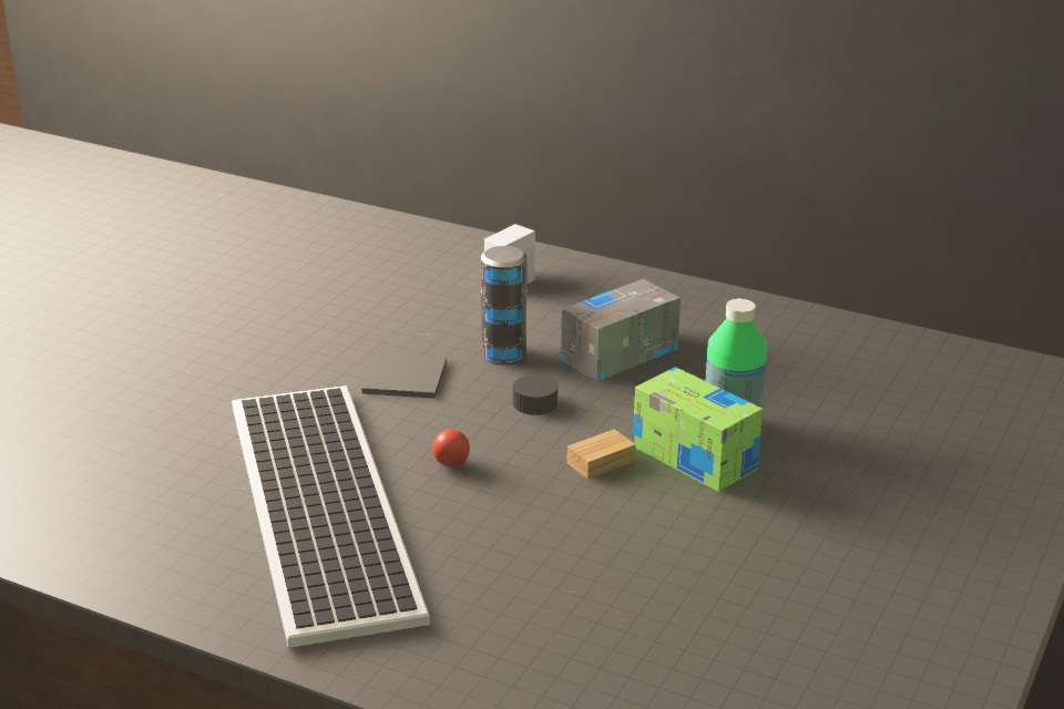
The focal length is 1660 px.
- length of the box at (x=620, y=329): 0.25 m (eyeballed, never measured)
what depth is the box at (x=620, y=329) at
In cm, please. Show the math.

Actual span ≈ 15.0 cm
Opposite edges: (561, 352), (680, 307)
Span in pixels = √((680 − 561)² + (352 − 307)²) = 127 px
Distance = focal length × actual span / span in pixels = 1660 × 15.0 / 127 = 196.1 cm
